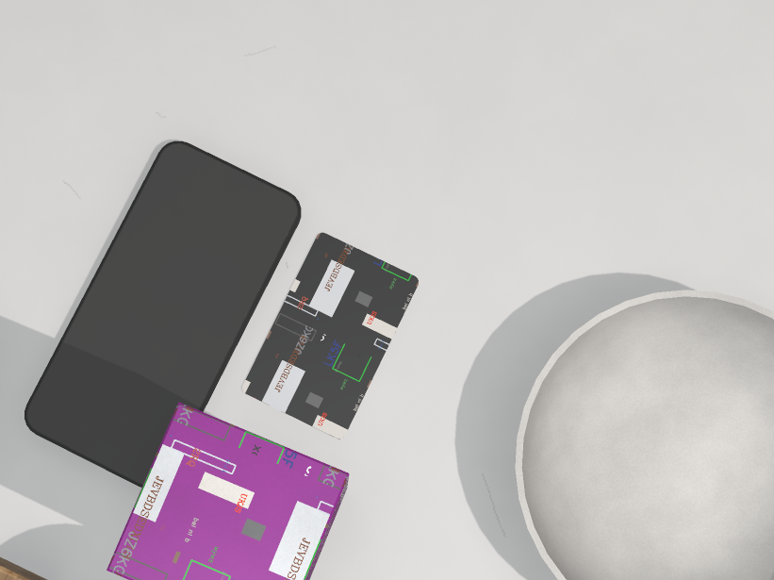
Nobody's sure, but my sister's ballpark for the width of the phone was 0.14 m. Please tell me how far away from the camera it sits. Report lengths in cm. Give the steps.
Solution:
Actual size ≈ 7.6 cm
Opposite edges: (93, 276), (233, 350)
Size in pixels = sqrt((233 - 93)^2 + (350 - 276)^2) = 158 px
Focal length ≈ 1680 px
Distance from the camera = focal length * actual size / size in pixels = 1680 * 7.6 / 158 = 80.8 cm
